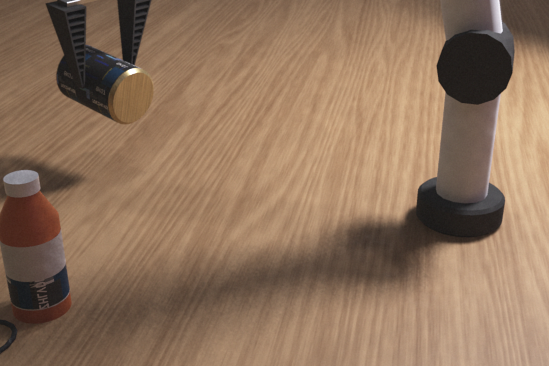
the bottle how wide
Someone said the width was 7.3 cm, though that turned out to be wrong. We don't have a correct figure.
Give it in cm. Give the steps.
Depth ~ 69.4 cm
Edges: (1, 251), (62, 241)
Span in pixels = sqrt((62 - 1)**2 + (251 - 241)**2) = 62 px
Focal length ~ 750 px
Actual span = depth * span in pixels / focal length = 69.4 * 62 / 750 = 5.7 cm
